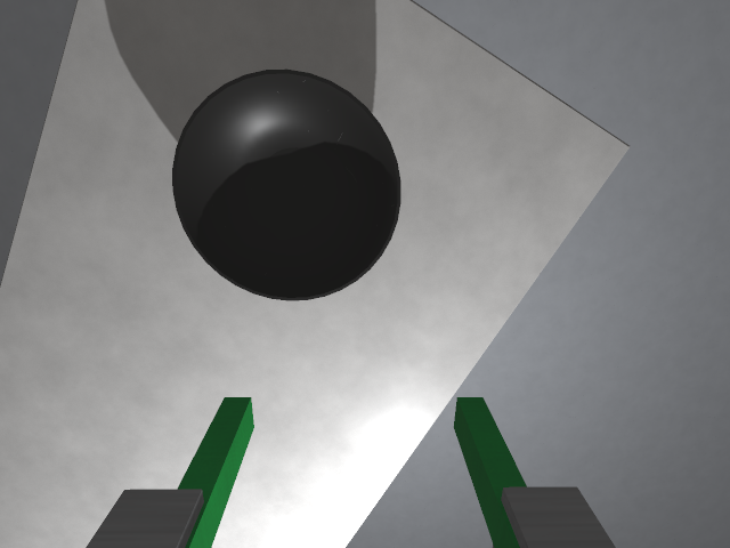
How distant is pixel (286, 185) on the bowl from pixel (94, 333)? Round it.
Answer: 11 inches.
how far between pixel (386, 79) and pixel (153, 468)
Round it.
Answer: 21 inches.
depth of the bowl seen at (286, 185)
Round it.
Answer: 15 inches.
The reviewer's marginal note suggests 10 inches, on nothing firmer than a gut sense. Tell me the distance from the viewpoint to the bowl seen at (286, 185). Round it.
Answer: 15 inches.
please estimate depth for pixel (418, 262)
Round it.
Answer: 16 inches.
